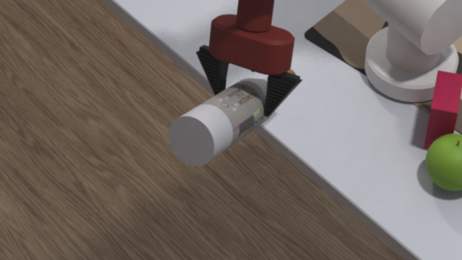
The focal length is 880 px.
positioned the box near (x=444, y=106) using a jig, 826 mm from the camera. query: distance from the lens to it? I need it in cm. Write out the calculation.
Distance = 82.6 cm (from the question)
There's nothing to calculate: the depth is 82.6 cm.
